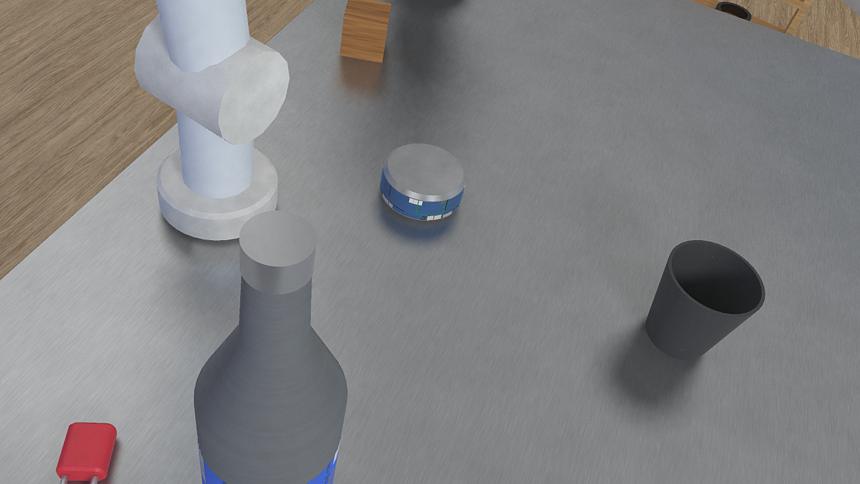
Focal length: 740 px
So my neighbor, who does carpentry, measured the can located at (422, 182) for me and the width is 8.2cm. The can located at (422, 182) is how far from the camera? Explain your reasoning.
Actual size: about 8.2 cm (your figure)
Edges: (382, 173), (464, 190)
Size in pixels = sqrt((464 - 382)^2 + (190 - 173)^2) = 84 px
Depth = focal length * actual size / size in pixels = 740 * 8.2 / 84 = 72.2 cm
